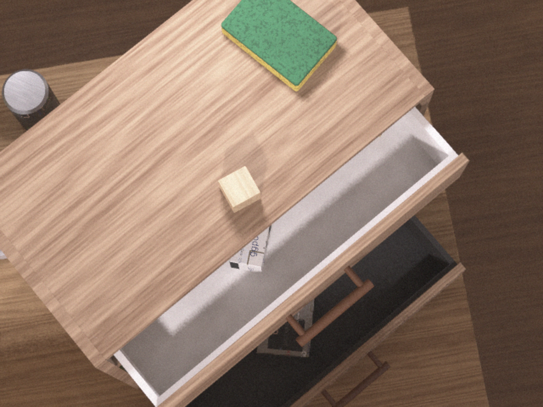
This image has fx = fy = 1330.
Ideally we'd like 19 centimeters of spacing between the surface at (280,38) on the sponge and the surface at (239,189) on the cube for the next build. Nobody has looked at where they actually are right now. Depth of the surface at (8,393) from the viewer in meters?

About 1.9 metres from the camera.

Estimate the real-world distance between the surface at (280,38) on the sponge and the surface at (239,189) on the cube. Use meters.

The distance is about 0.17 metres.

